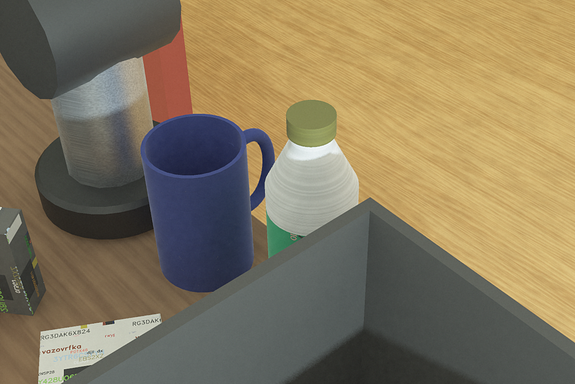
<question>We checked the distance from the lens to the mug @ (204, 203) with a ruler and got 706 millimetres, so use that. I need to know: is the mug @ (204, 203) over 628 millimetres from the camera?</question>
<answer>Yes.</answer>
